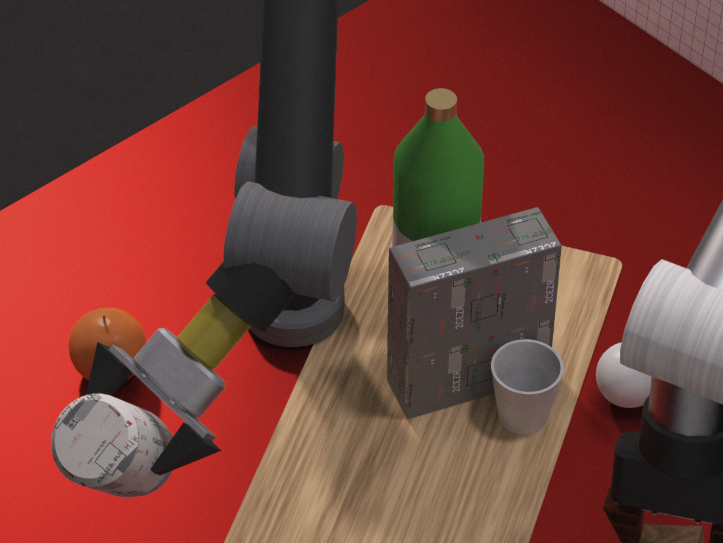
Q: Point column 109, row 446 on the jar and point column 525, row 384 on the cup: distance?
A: 0.62 metres.
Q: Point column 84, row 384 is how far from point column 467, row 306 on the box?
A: 0.41 metres.
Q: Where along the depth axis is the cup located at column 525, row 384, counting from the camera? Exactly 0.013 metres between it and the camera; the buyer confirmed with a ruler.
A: It looks closer to 2.3 metres, so I'd double-check that 0.013 metres.
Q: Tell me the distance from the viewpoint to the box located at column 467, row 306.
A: 2.2 metres.
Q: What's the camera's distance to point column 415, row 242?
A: 2.19 metres.
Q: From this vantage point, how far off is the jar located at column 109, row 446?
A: 1.79 metres.
